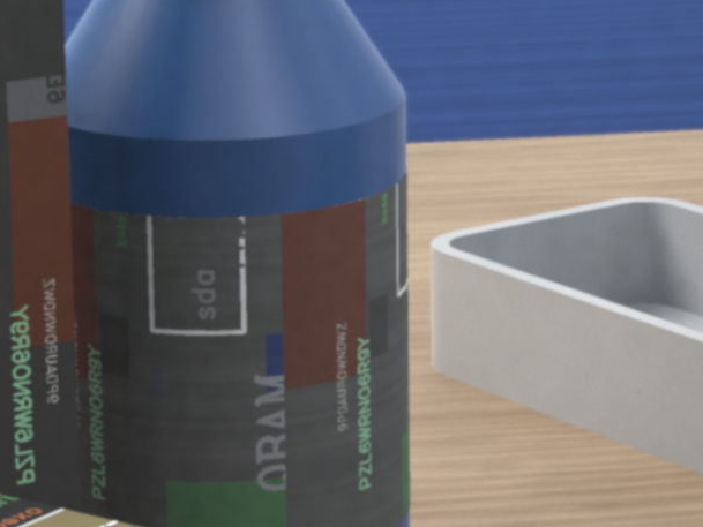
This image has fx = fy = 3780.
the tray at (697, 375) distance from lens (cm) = 62.3
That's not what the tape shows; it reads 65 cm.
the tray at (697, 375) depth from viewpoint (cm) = 65
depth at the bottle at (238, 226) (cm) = 55.2
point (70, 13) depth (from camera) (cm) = 235.8
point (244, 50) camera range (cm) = 55.3
